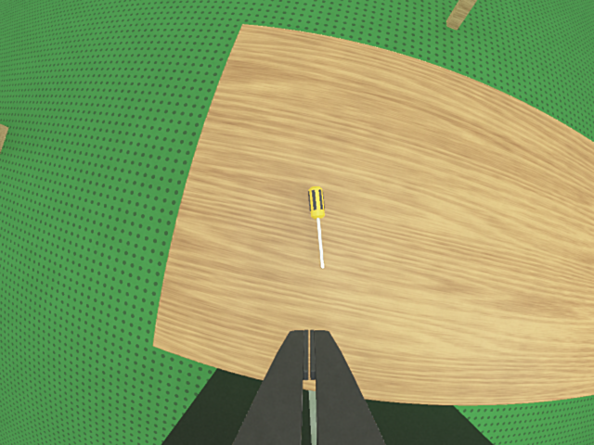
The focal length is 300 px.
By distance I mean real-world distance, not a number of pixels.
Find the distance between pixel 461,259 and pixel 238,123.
approx. 377 mm

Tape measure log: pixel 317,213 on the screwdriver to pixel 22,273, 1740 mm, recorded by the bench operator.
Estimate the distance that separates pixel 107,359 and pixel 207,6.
approx. 1838 mm

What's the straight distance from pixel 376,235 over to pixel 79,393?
approx. 1661 mm

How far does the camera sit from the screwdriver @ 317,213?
approx. 382 mm

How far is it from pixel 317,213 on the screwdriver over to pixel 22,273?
1740 mm

